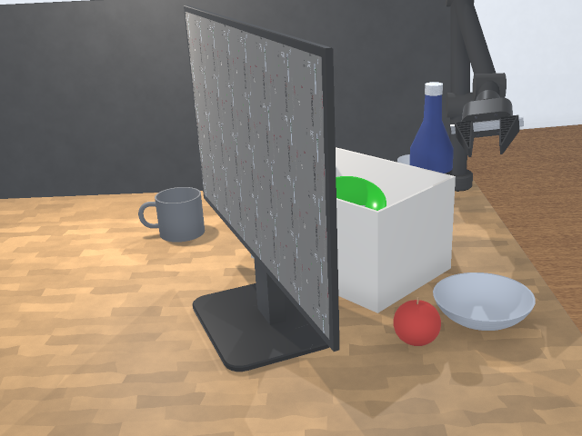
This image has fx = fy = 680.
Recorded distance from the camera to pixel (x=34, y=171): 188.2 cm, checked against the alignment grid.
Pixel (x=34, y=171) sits 188.2 cm from the camera.
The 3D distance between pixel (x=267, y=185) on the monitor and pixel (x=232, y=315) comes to 28.3 cm.
